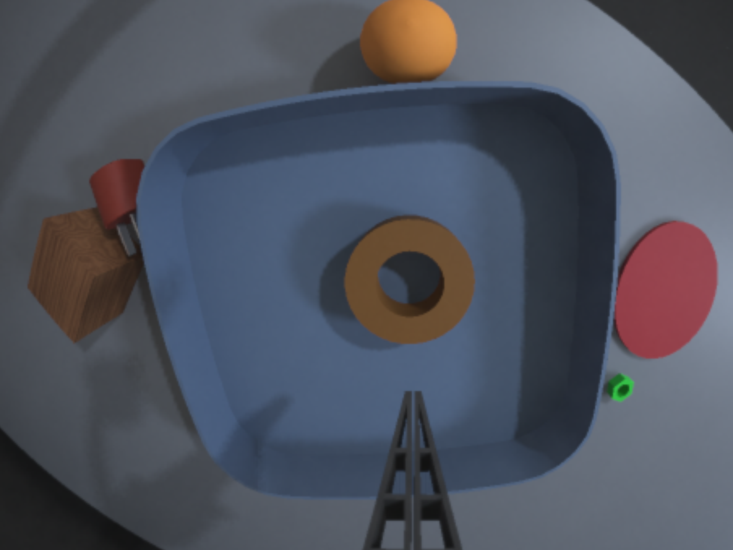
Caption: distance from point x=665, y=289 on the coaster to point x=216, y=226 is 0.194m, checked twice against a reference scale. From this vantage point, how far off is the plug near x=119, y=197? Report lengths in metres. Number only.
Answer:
0.115
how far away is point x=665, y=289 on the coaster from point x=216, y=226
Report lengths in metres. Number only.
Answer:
0.194
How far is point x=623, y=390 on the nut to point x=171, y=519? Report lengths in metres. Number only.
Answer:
0.297
